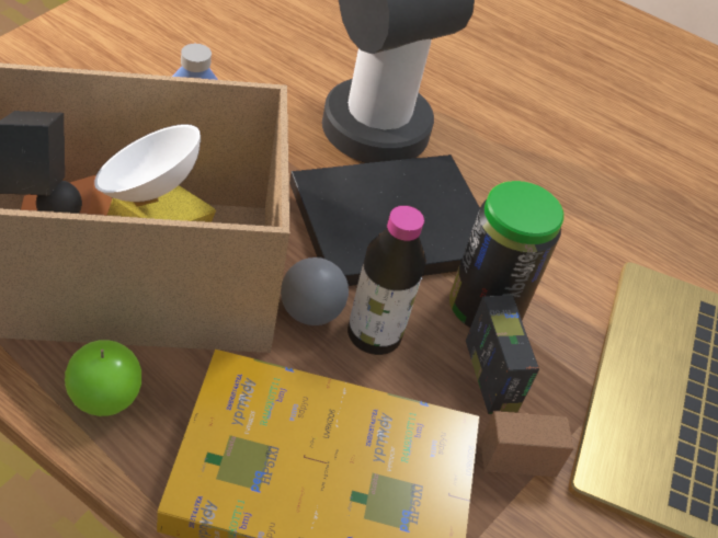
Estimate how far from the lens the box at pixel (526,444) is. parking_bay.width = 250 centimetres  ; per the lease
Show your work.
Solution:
True span ≈ 8.1 cm
Opposite edges: (480, 440), (572, 447)
Span in the image = √((572 − 480)² + (447 − 440)²) = 92 px
Focal length ≈ 970 px
Depth = focal length × true span ÷ span in the image = 970 × 8.1 ÷ 92 = 85.4 cm
